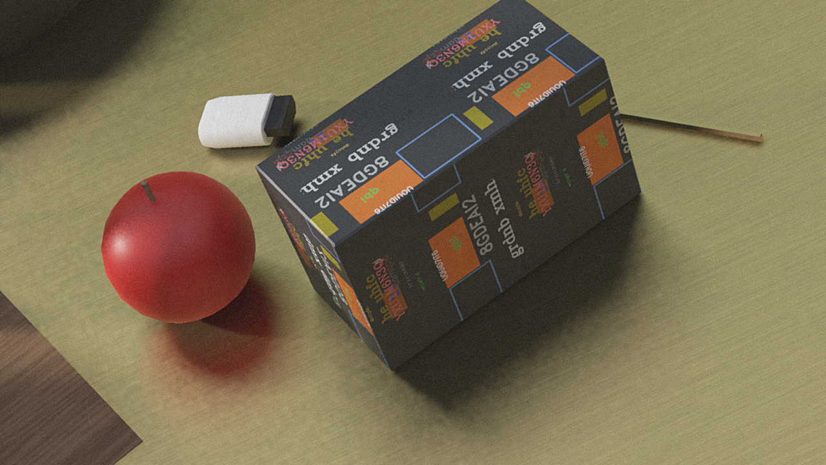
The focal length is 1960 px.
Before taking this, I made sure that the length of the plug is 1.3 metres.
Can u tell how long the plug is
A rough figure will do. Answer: Roughly 0.04 metres. The 1.3 metres figure must have the wrong number or unit.
